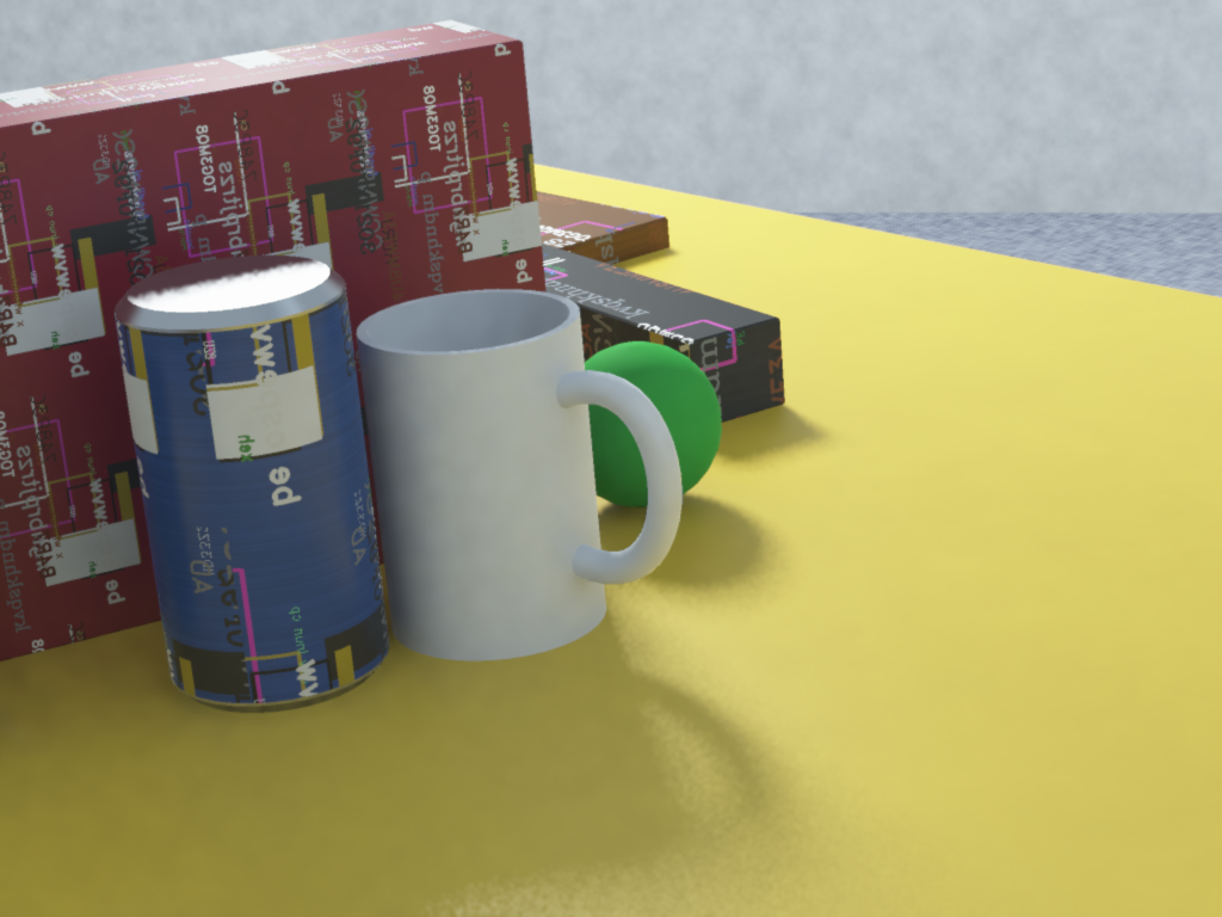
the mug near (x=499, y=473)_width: 9.4 cm
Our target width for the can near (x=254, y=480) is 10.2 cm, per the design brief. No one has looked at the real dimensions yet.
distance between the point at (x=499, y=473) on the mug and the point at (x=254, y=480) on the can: 7.4 cm
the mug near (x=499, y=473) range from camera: 72.7 cm
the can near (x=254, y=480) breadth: 6.4 cm
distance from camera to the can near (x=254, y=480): 69.6 cm
